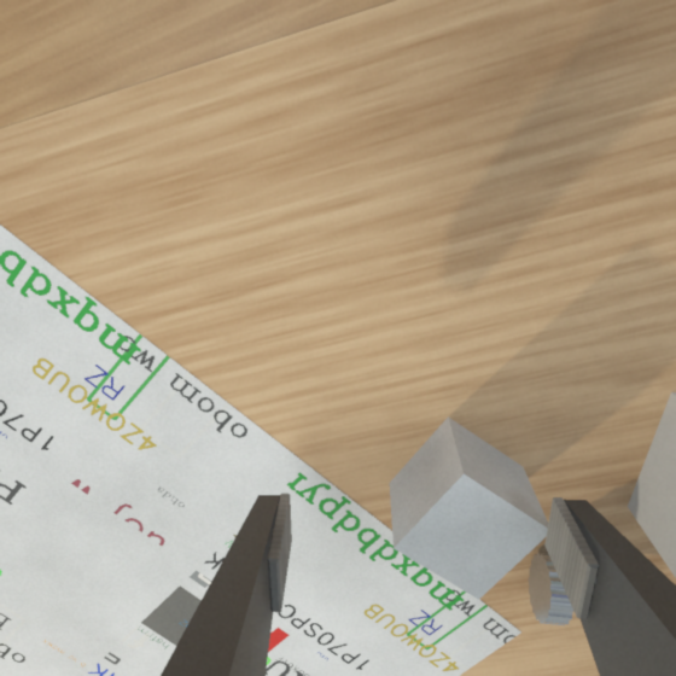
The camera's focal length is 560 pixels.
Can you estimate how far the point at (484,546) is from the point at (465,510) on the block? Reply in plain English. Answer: Straight-line distance, the point at (465,510) on the block to the point at (484,546): 12 mm.
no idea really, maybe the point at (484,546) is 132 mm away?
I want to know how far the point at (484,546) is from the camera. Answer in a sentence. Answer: Measured from the camera, the point at (484,546) is 140 mm away.
